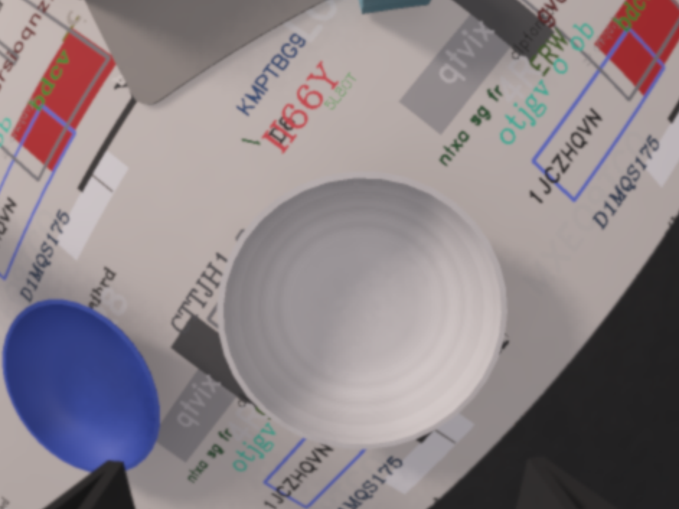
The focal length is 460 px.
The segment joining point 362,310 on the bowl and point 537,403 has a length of 104 cm.
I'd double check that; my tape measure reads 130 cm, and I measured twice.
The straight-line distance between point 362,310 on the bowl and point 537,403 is 130 cm.
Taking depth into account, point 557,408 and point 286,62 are 145.3 cm apart.
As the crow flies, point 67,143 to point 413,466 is 34.8 cm.
